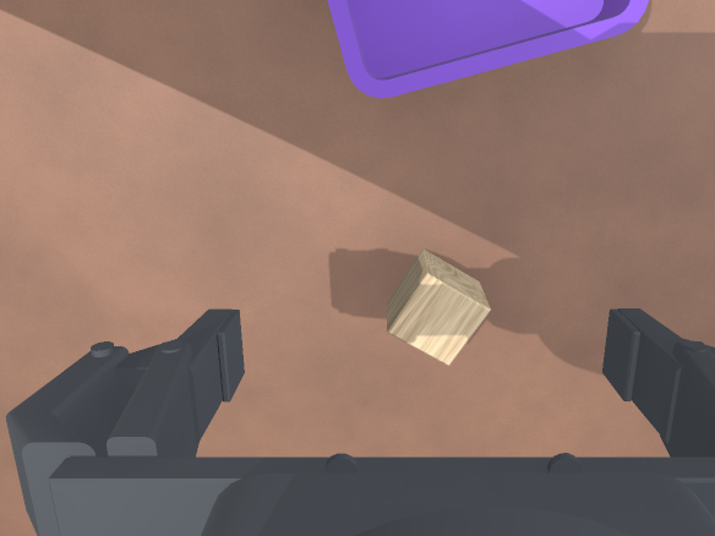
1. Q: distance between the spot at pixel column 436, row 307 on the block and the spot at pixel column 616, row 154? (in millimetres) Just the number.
94
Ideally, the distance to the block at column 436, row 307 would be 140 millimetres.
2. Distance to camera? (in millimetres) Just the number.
208
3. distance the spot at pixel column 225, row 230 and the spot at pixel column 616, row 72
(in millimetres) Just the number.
166
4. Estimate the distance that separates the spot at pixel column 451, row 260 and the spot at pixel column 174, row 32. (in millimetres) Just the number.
139
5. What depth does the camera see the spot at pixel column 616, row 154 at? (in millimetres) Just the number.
212
